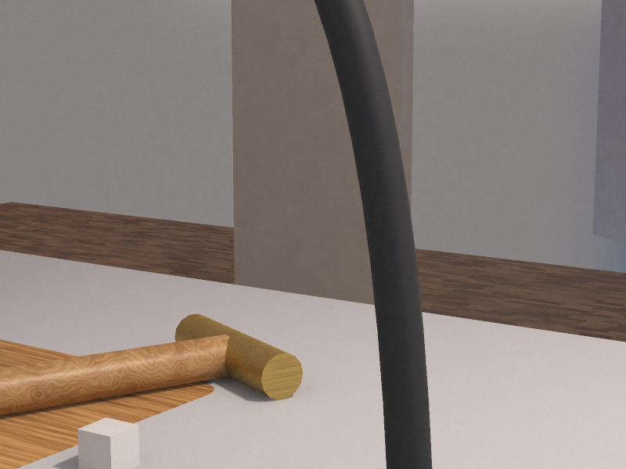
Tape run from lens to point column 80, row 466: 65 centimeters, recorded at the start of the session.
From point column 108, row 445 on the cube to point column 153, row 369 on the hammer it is 13.9 centimeters.
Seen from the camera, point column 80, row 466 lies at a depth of 65 centimeters.
